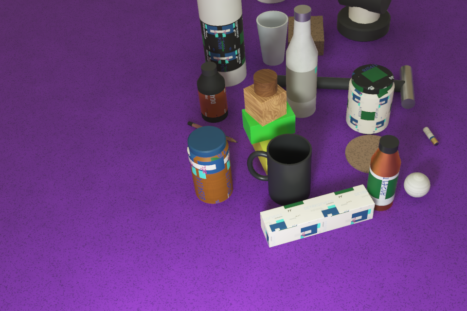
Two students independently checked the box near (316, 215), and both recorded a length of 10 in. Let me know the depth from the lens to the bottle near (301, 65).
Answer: It's 55.3 in away.
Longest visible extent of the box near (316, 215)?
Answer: It's 10 in long.
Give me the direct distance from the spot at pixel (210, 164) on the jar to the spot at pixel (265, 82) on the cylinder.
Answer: Straight line: 8.9 in.
